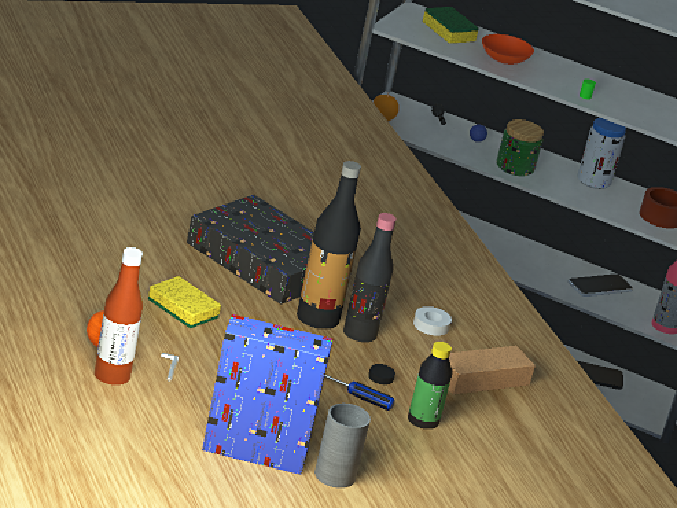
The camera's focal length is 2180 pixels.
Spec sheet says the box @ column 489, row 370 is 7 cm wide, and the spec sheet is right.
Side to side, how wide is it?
7 cm
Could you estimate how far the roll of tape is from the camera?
383 cm
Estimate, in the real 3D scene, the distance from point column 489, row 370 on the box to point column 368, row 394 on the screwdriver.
23 cm
